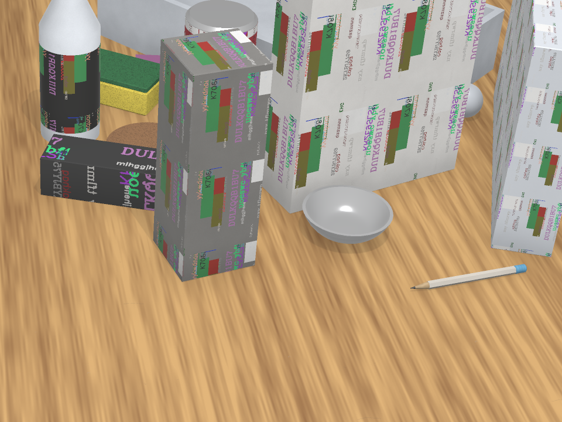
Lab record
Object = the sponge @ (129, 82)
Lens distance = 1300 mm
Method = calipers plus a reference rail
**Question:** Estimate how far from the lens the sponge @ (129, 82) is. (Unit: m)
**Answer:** 1.3

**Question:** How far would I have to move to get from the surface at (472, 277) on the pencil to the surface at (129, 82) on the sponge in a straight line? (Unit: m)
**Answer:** 0.408

